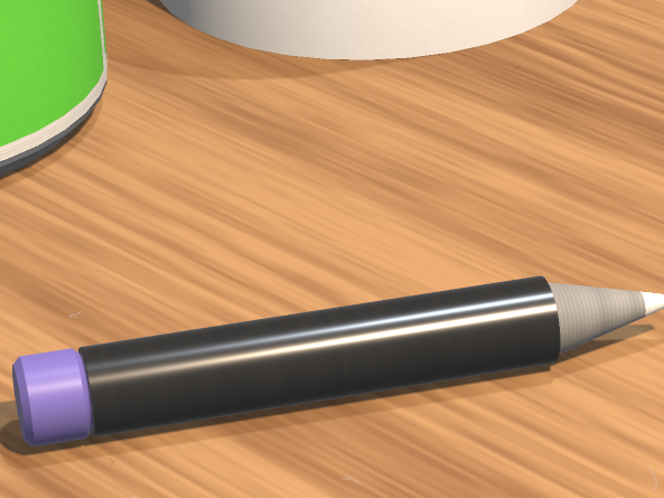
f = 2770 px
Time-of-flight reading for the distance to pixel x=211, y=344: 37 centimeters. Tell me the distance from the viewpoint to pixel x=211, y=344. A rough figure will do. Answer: 37 centimeters
